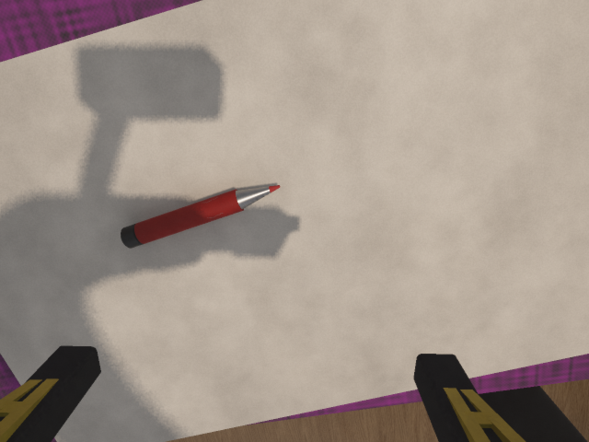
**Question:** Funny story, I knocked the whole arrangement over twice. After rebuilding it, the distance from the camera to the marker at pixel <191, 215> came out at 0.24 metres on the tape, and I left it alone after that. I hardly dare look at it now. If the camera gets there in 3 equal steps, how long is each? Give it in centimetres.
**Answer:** 8cm

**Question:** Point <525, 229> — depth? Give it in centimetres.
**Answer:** About 26.1cm

